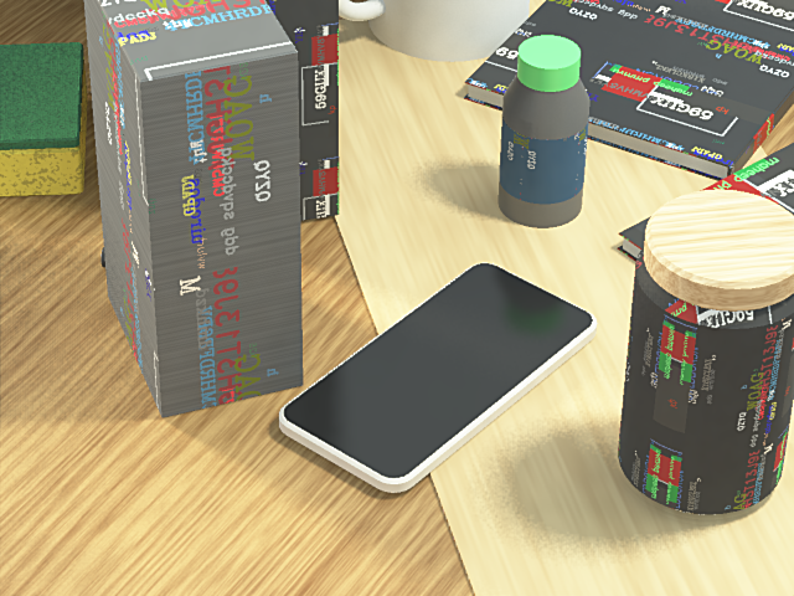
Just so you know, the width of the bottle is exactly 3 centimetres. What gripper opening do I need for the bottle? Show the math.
Real span ≈ 3.0 cm (from the question)
No estimate is needed, so the answer is 3.0 cm.
